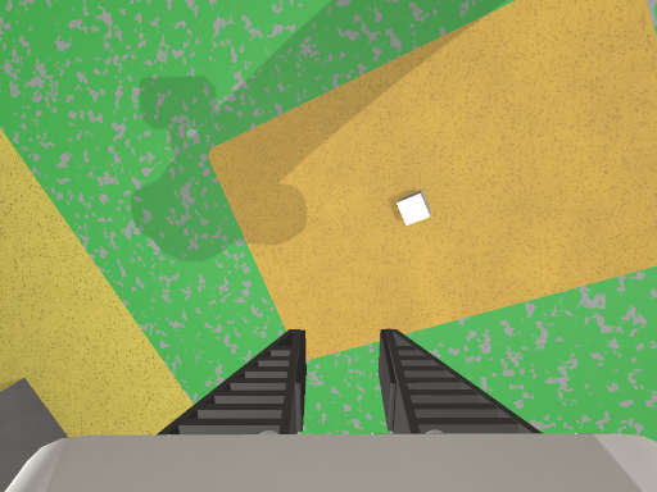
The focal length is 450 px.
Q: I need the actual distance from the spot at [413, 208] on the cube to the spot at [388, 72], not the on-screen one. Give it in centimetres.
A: 12 centimetres.
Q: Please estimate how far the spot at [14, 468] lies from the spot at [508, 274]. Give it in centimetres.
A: 181 centimetres.
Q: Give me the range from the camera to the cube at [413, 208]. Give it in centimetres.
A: 41 centimetres.
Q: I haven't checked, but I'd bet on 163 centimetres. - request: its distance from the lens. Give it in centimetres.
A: 41 centimetres.
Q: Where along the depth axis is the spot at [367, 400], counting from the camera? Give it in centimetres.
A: 50 centimetres.
